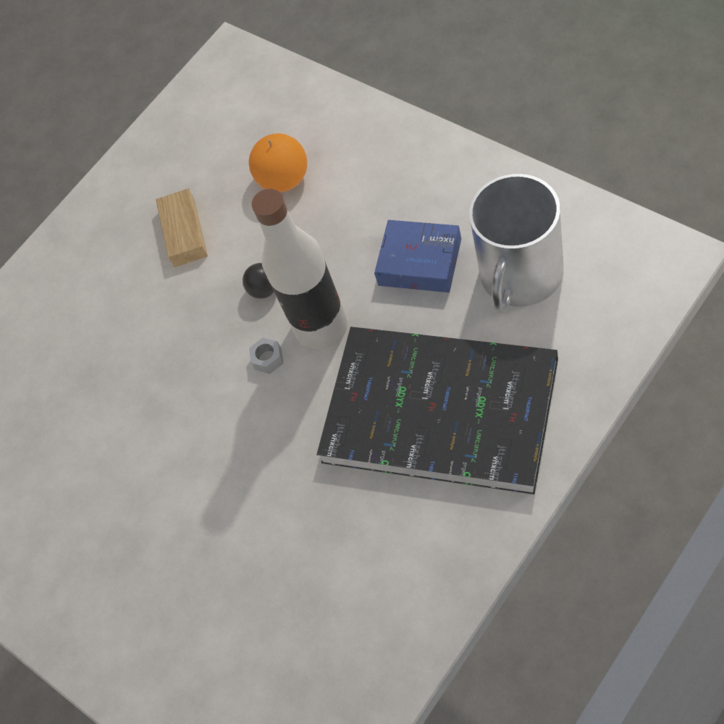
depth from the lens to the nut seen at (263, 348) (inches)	50
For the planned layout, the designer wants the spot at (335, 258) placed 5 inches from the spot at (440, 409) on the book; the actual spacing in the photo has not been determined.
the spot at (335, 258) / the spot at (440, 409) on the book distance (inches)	10
